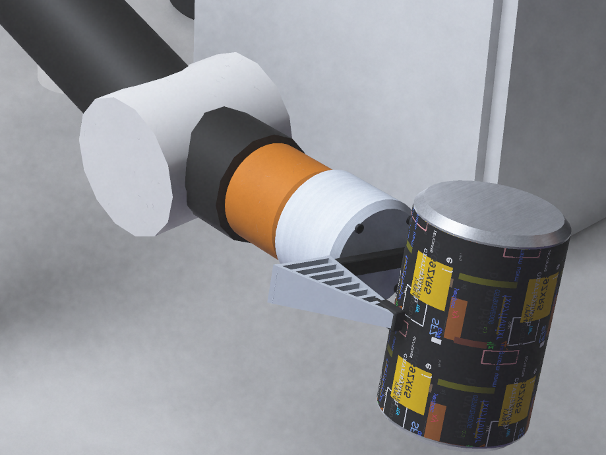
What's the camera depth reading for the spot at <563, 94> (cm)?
approximately 150.3 centimetres
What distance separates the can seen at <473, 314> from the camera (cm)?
approximately 89.2 centimetres
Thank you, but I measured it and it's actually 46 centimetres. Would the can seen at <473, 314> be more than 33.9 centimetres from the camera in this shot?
yes
